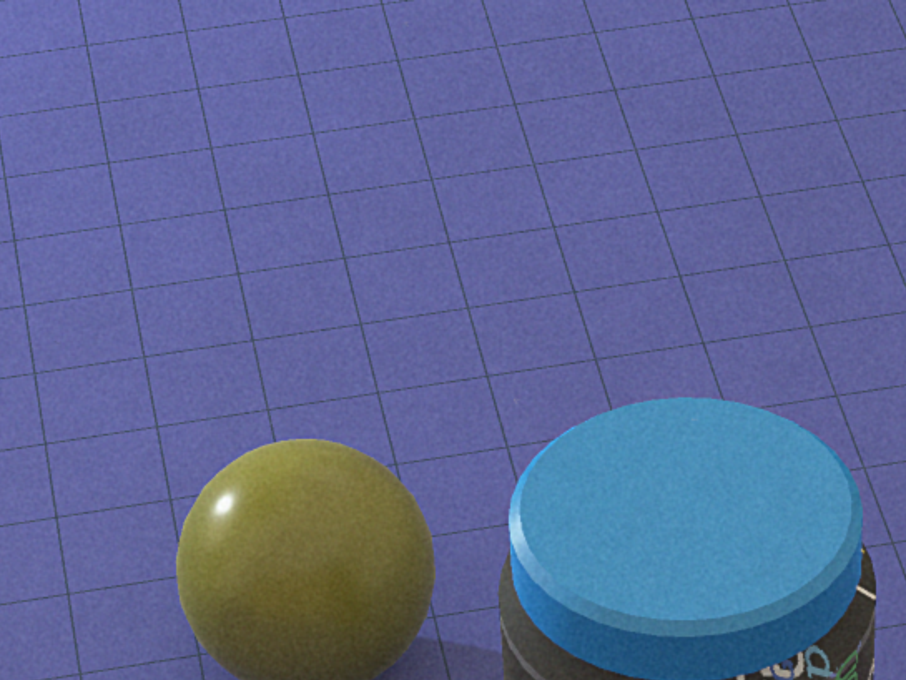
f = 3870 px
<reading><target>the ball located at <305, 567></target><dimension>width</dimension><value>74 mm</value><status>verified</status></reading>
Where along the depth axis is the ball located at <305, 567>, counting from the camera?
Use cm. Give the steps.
Actual size ≈ 7.4 cm (your figure)
Endpoints: (214, 477), (396, 659)
Size in pixels = sqrt((396 - 214)^2 + (659 - 477)^2) = 257 px
Distance = focal length * actual size / size in pixels = 3870 * 7.4 / 257 = 111.4 cm
